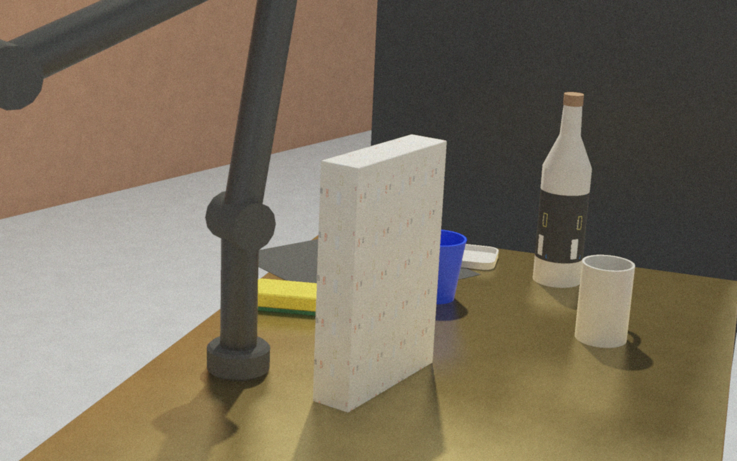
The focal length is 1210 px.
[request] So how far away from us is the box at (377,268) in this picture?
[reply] 1.42 metres
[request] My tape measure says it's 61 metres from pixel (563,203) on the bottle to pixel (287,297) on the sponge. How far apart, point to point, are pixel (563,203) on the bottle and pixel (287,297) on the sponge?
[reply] 61 metres can't be right. It looks like about 0.46 metres.
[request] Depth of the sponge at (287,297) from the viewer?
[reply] 1.73 metres
